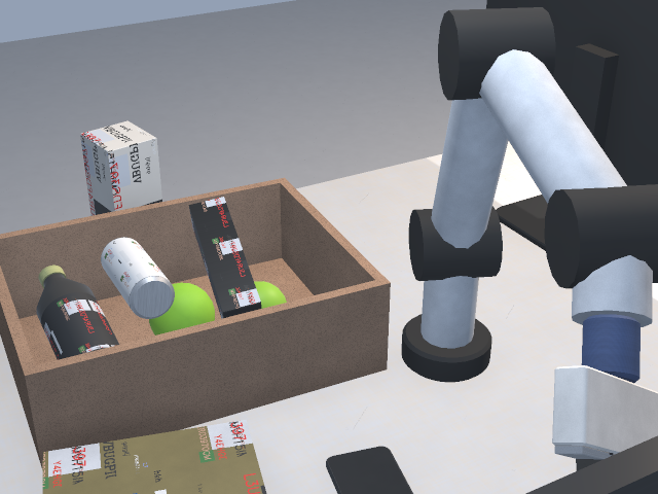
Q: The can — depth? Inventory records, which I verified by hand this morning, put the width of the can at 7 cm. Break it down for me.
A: True size ≈ 7.0 cm (from the question)
Opposite edges: (119, 291), (154, 264)
Apparent size = sqrt((154 - 119)^2 + (291 - 264)^2) = 44 px
Focal length ≈ 960 px
Distance = focal length * true size / apparent size = 960 * 7.0 / 44 = 152.7 cm
